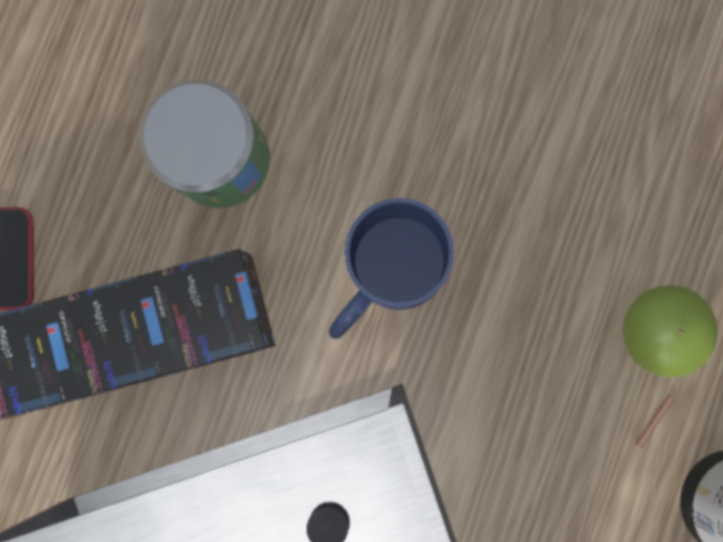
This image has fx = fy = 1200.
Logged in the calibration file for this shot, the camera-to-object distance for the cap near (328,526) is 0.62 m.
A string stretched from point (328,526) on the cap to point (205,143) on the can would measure 0.3 m.
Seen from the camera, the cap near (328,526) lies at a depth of 0.62 m.
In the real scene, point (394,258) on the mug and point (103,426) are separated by 0.25 m, point to point.
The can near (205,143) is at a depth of 0.8 m.
